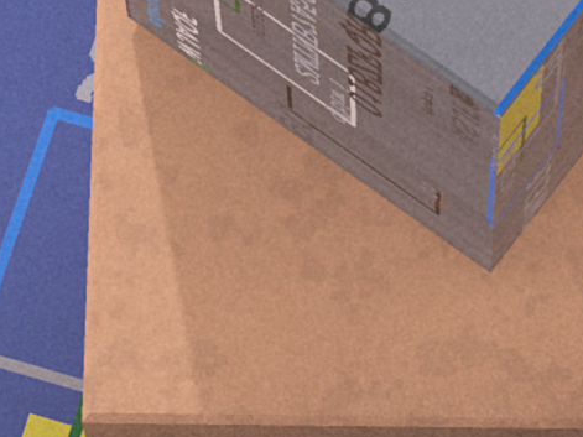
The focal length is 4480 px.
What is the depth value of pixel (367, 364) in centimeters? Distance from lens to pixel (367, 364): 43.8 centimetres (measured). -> 43.8 centimetres
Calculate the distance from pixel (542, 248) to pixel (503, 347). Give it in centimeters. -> 1.1 centimetres
